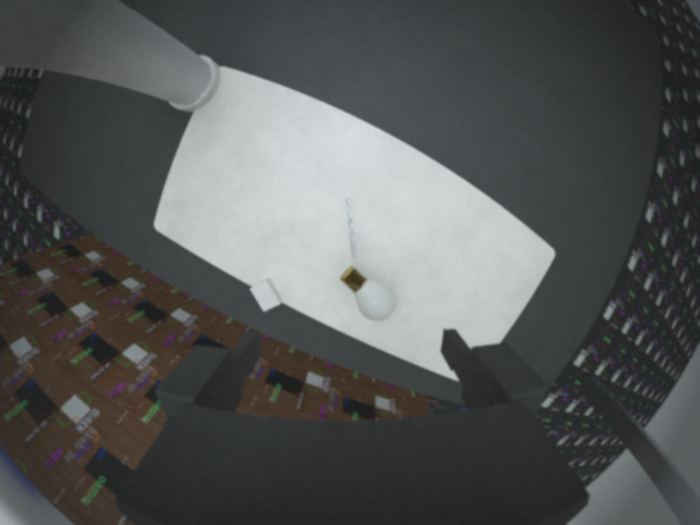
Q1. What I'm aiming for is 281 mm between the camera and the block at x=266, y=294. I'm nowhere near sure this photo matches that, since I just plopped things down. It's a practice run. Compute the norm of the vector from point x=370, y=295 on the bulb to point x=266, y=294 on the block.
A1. I get 149 mm.

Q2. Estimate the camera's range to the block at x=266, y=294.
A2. Depth: 373 mm.

